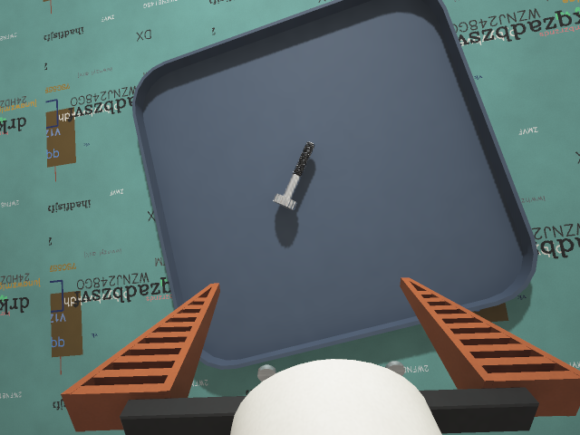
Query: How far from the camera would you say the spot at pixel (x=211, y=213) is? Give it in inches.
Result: 10.1
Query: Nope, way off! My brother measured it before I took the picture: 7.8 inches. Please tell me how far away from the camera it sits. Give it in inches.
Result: 7.8
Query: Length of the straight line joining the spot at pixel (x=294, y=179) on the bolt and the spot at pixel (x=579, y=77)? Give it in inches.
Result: 7.2
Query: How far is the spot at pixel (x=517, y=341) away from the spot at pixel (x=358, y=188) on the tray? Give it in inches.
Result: 4.8
